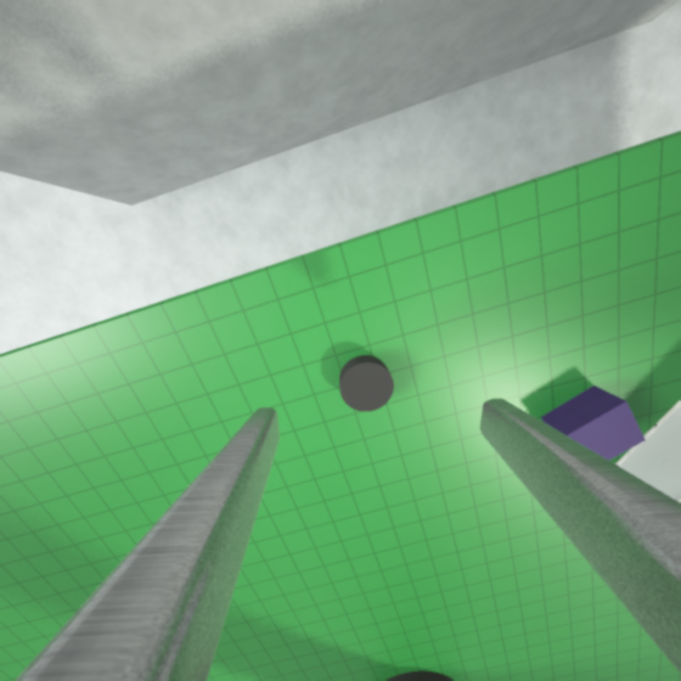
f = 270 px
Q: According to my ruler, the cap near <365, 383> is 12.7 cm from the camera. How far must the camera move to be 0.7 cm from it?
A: 12 cm.
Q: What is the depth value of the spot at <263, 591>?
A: About 18.2 cm.
